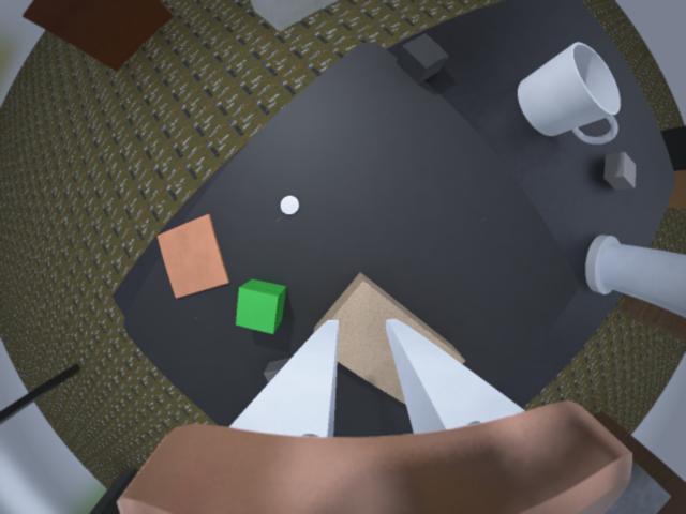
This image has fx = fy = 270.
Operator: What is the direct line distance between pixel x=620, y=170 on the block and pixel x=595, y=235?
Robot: 11.1 cm
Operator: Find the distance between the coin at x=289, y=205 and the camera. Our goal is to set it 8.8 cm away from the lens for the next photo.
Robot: Depth: 26.7 cm.
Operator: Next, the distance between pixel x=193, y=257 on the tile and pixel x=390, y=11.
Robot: Approximately 158.7 cm.
